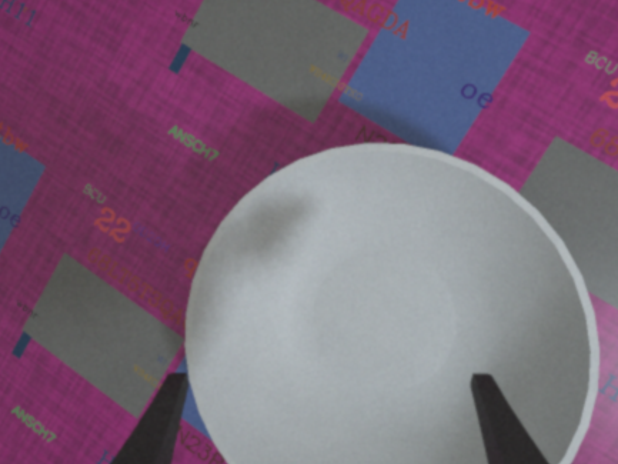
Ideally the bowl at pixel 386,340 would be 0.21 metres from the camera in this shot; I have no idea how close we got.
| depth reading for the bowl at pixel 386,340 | 0.23 metres |
